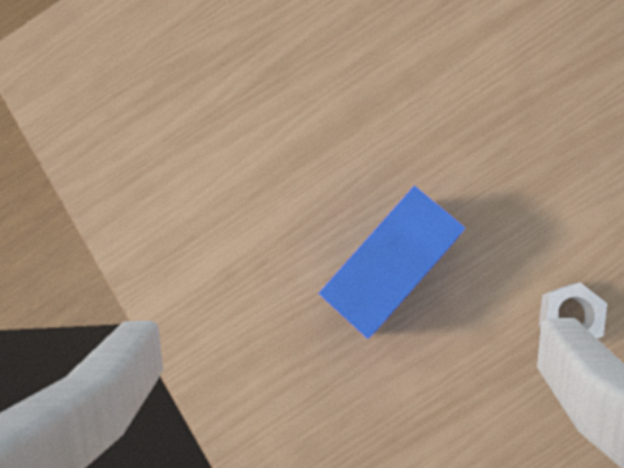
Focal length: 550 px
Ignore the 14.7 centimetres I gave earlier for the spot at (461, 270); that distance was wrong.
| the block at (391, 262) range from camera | 23.2 centimetres |
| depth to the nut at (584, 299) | 24.5 centimetres |
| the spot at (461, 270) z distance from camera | 26.8 centimetres |
